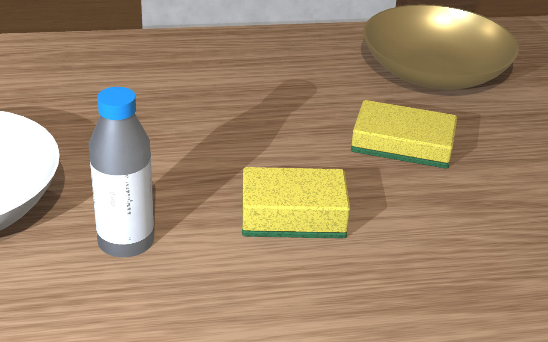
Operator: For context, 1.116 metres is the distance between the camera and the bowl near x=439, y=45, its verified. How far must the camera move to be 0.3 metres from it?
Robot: 0.816 metres.
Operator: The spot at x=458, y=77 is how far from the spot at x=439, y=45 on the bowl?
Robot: Approx. 0.147 metres.
